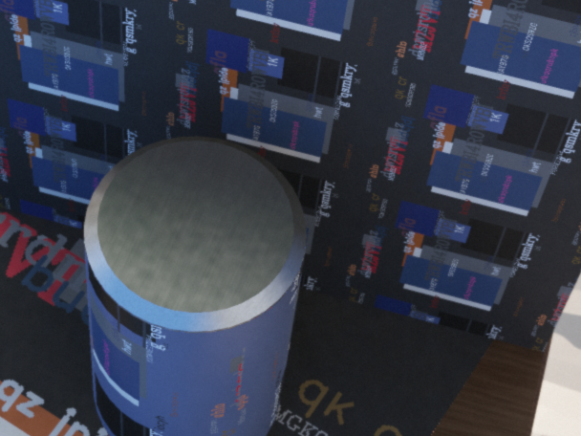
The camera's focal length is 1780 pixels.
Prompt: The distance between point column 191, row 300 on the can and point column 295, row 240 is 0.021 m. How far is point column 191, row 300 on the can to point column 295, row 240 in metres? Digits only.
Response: 0.021

